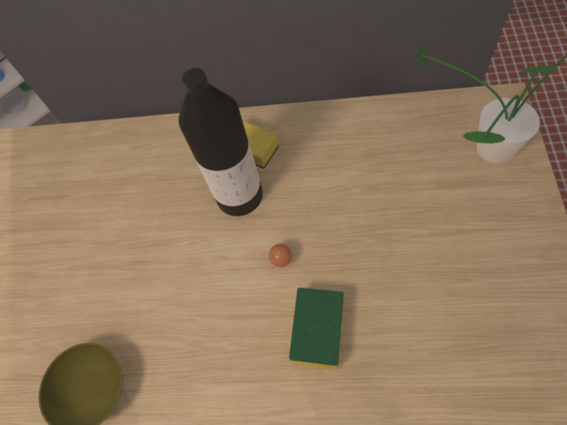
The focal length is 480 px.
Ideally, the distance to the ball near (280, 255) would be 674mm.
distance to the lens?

778mm.

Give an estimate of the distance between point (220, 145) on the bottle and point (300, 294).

261mm.

